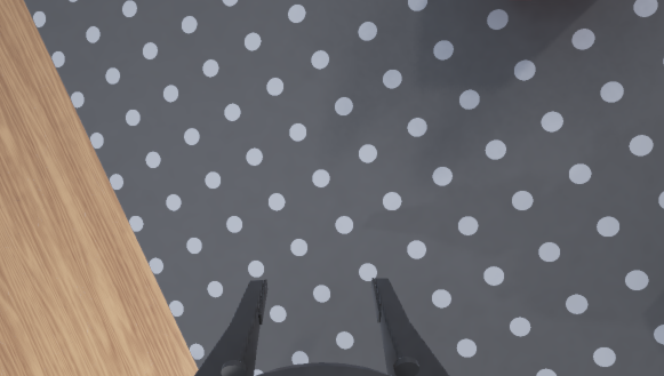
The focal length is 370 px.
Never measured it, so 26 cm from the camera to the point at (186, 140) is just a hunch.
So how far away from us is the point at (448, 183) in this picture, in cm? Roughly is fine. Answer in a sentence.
The depth at the point at (448, 183) is 15 cm.
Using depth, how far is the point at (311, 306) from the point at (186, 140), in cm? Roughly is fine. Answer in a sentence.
The distance from the point at (311, 306) to the point at (186, 140) is 9 cm.
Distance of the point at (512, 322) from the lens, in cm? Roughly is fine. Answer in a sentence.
Measured from the camera, the point at (512, 322) is 14 cm away.
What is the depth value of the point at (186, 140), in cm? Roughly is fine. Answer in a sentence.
Relative to the camera, the point at (186, 140) sits at a depth of 17 cm.
